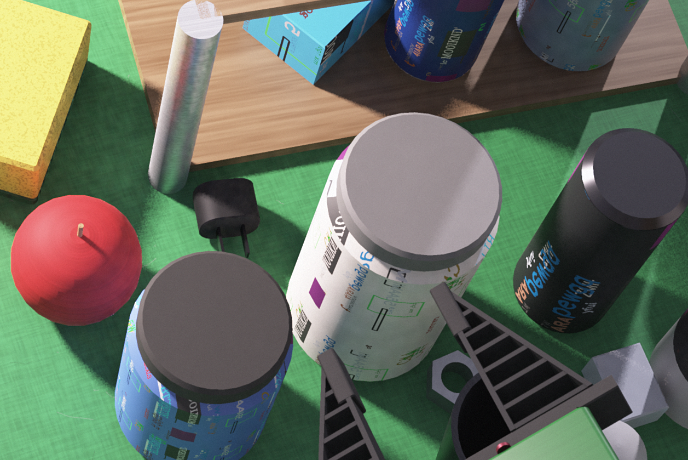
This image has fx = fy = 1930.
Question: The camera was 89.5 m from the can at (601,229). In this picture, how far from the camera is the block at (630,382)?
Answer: approximately 97.3 cm

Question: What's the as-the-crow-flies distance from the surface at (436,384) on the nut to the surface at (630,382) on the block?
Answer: approximately 9.9 cm

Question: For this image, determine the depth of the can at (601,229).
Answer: I think there's been a mix-up: it looks like 89.5 cm, not 89.5 m.

